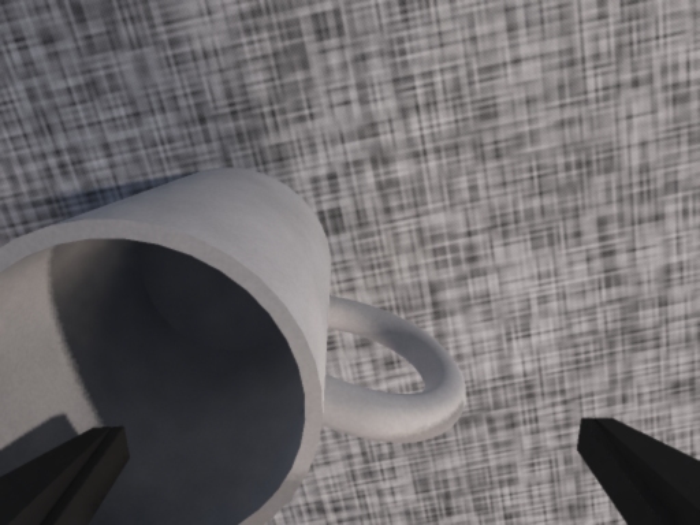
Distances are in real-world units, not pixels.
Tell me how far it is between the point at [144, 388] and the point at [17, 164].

9 cm.

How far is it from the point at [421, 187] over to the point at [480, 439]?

10 cm.

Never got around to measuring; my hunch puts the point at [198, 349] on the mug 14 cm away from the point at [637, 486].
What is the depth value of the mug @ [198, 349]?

17 cm.

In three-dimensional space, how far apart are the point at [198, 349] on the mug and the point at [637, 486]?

13 cm.

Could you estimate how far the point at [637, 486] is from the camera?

8 cm.

